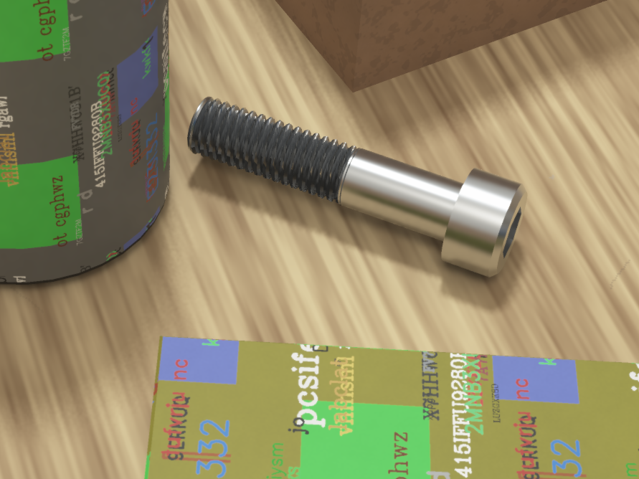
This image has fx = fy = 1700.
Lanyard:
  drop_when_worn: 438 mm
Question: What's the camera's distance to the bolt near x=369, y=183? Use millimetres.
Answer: 425

